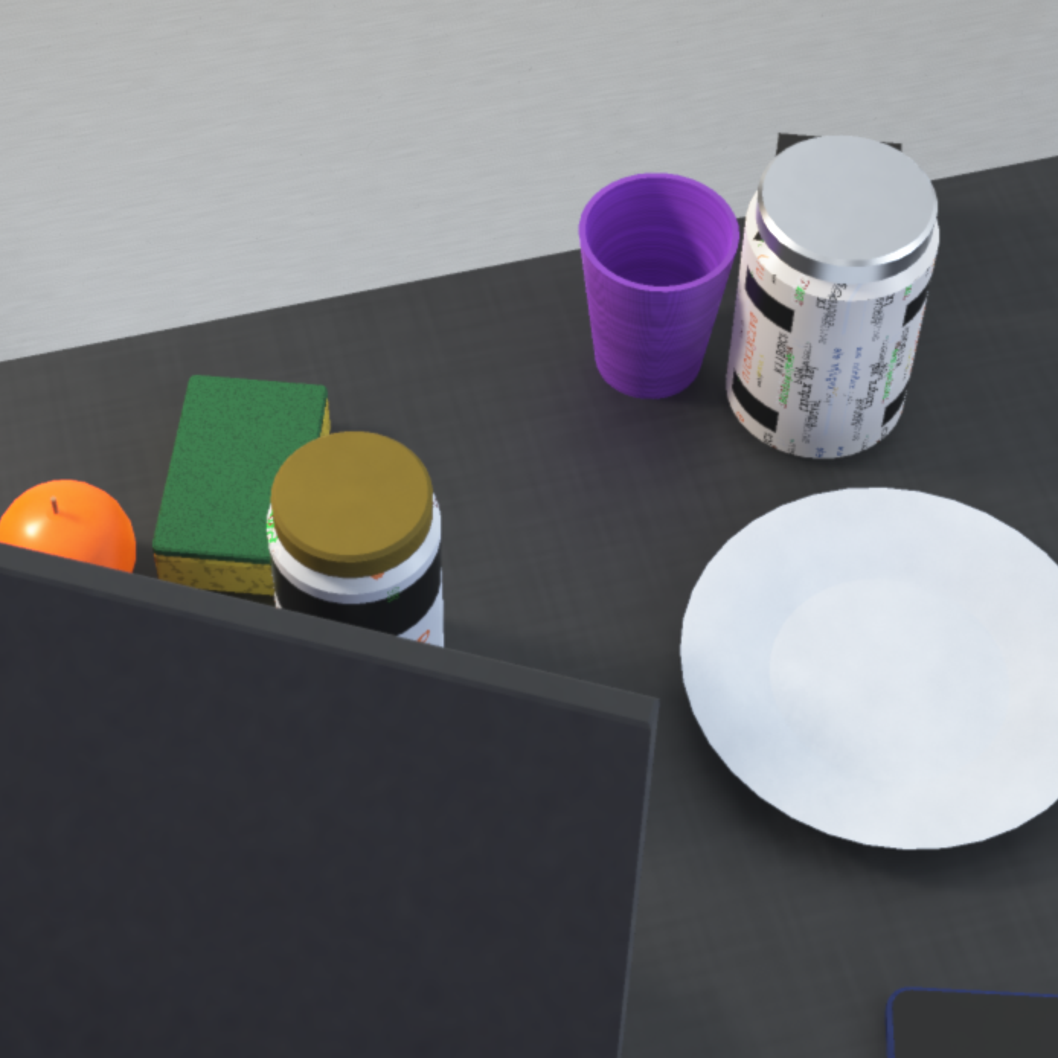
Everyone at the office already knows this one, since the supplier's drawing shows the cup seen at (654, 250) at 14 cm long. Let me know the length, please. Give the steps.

True size ≈ 14.0 cm (as stated)
Answer: 14.0 cm
